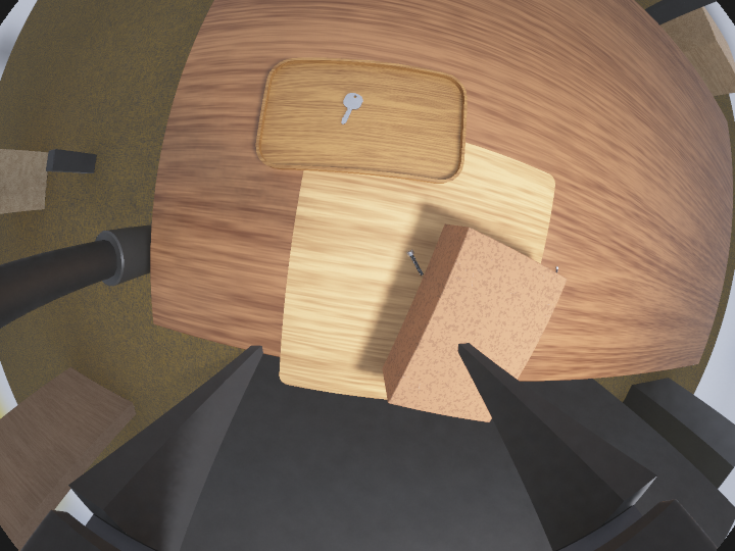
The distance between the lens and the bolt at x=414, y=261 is 13 inches.
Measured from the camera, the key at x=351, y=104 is 11.3 inches away.
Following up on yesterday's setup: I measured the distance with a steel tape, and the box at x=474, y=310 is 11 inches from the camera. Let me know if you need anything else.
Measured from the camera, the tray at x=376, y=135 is 12.2 inches away.
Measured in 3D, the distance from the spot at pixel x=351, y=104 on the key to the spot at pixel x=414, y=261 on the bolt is 8.4 inches.
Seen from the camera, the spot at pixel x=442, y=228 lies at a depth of 13.4 inches.
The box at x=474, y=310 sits 11 inches from the camera.
